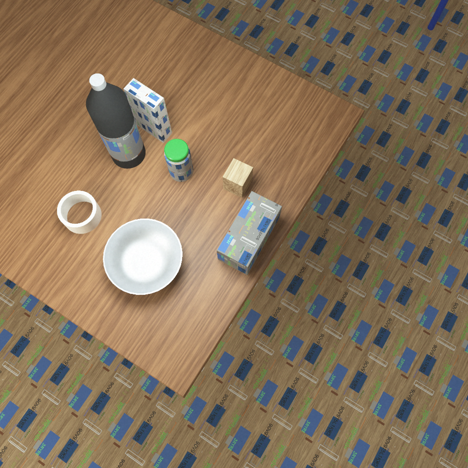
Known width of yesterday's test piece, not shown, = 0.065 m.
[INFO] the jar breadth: 0.057 m
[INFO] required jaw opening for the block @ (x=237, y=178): 0.068 m
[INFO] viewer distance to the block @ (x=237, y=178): 1.205 m
